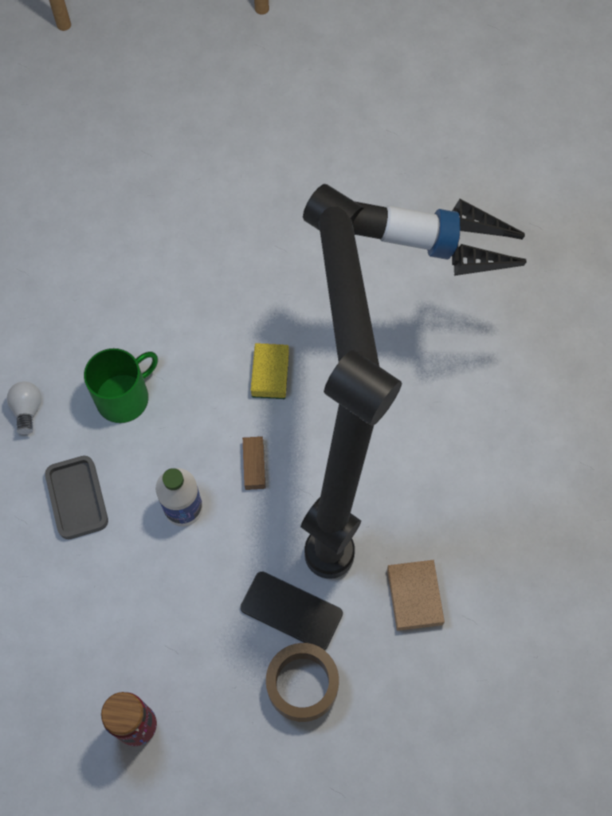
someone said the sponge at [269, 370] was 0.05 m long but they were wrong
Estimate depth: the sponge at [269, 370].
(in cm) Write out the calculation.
Physical size ≈ 9.1 cm
Edges: (268, 398), (271, 343)
Apparent size = √((271 − 268)² + (398 − 343)²) = 55 px
Focal length ≈ 1080 px
Depth = focal length × physical size ÷ apparent size = 1080 × 9.1 ÷ 55 = 178.7 cm
